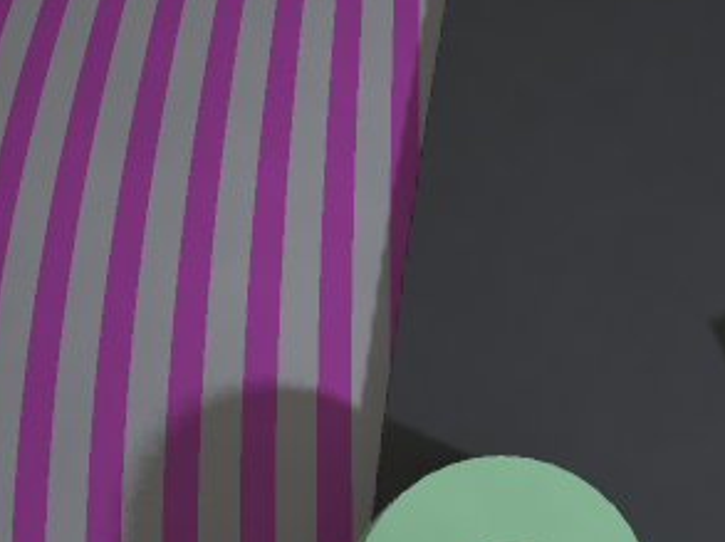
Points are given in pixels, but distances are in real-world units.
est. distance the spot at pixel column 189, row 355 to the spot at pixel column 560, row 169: 4.7 inches.
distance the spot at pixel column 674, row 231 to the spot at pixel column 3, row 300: 7.5 inches.
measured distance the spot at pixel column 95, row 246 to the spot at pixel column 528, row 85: 5.4 inches.
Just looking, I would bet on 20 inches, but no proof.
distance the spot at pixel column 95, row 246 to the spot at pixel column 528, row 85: 5.4 inches.
